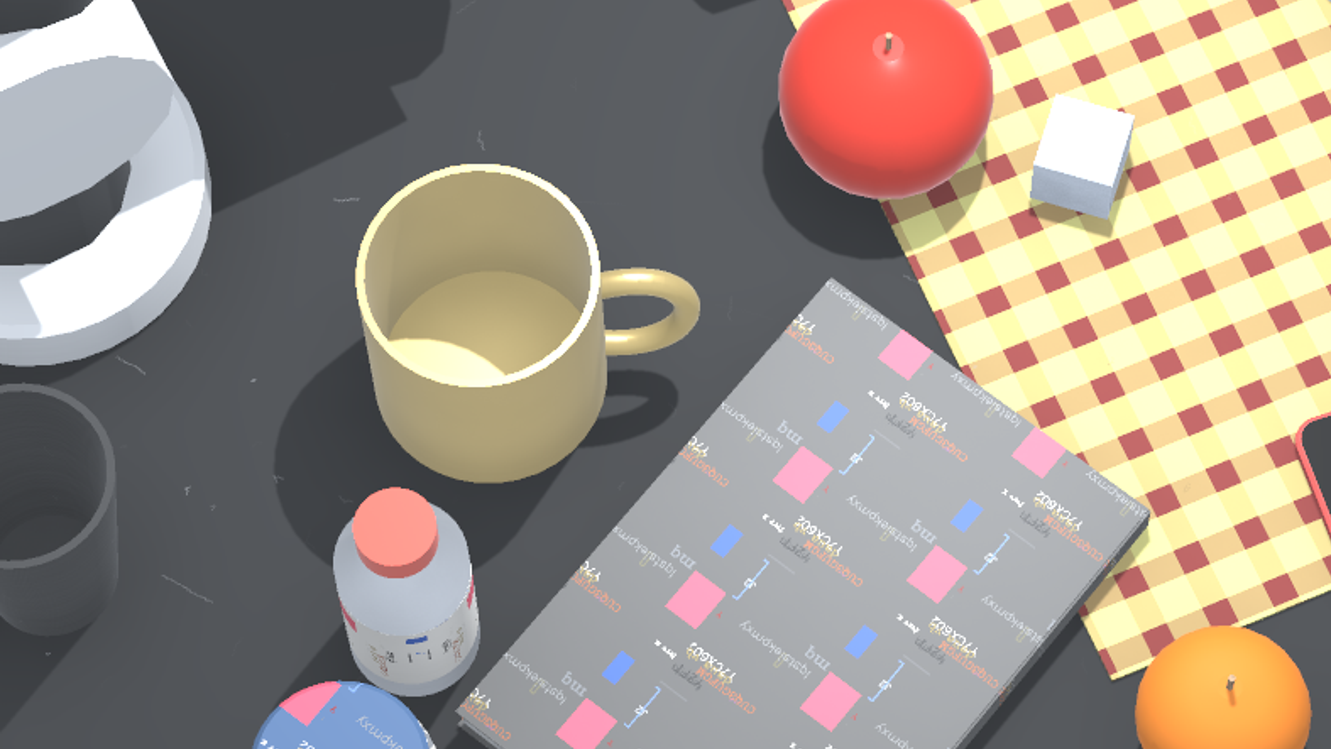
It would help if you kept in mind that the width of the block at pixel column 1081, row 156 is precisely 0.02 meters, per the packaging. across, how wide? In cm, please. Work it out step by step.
Physical size ≈ 2.0 cm (from the question)
No estimate is needed, so the answer is 2.0 cm.
